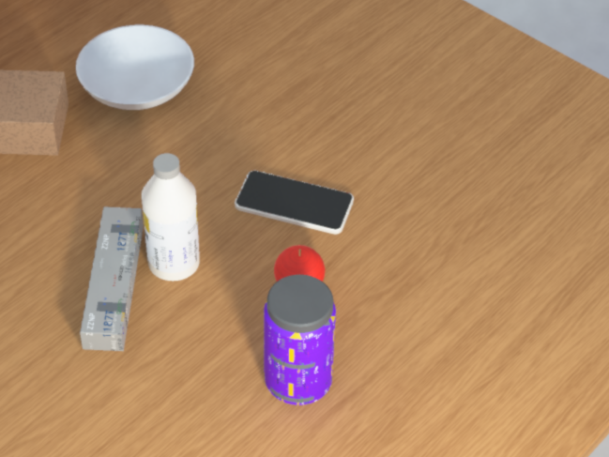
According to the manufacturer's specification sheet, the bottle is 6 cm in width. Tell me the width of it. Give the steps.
True size ≈ 6.0 cm, as given
No estimate is needed, so the answer is 6.0 cm.
